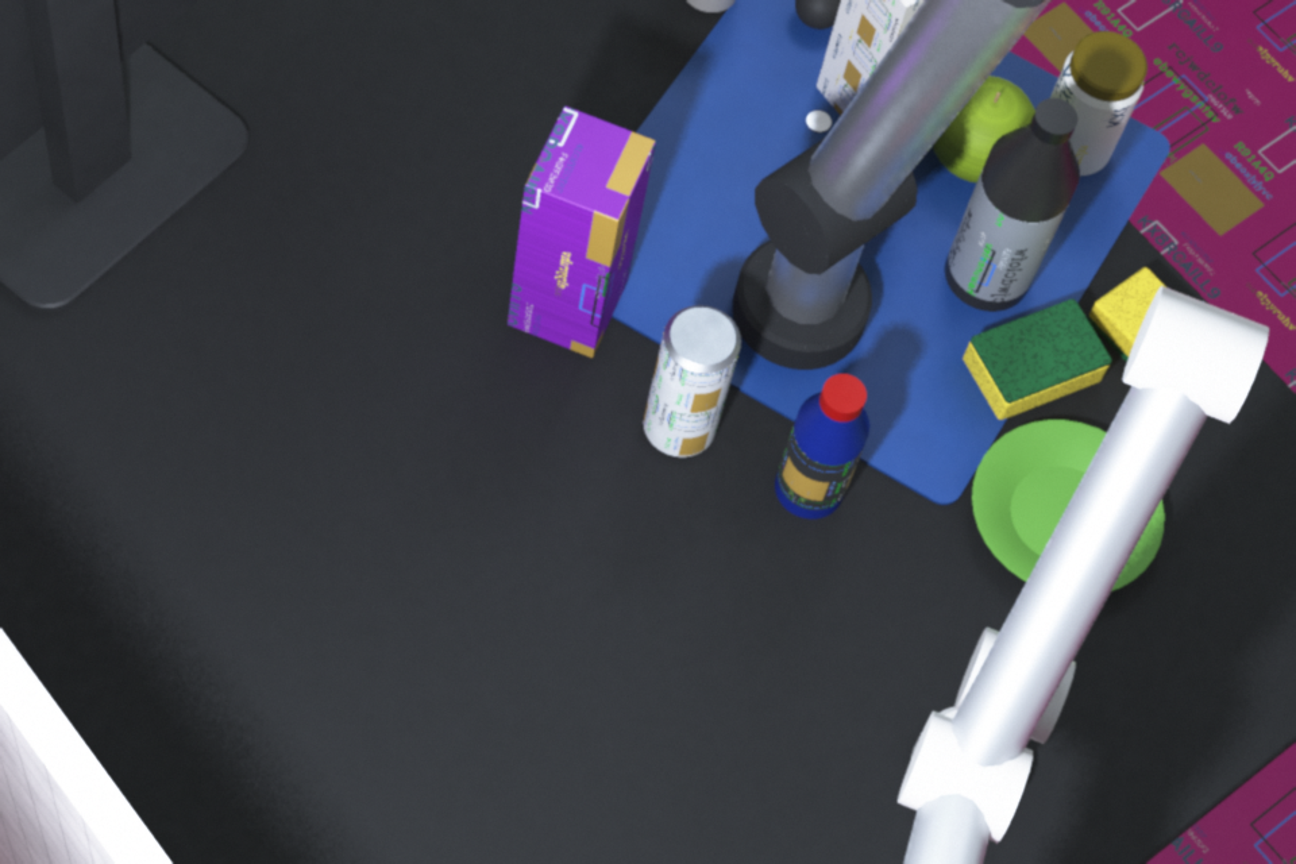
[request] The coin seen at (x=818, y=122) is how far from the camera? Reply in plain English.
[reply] The distance between the lens and the coin seen at (x=818, y=122) is 2.03 m.
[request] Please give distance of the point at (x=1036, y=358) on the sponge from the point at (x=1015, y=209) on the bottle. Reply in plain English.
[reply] The direct distance between the point at (x=1036, y=358) on the sponge and the point at (x=1015, y=209) on the bottle works out to 0.13 m.
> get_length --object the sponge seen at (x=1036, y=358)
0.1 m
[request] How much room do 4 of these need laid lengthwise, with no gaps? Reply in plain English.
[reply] That would be 0.4 m.
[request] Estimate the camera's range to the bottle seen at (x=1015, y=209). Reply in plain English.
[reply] In camera coordinates, the bottle seen at (x=1015, y=209) has a depth of 1.94 m.
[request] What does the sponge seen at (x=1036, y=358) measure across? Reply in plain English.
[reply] For the sponge seen at (x=1036, y=358), the width is 0.07 m.
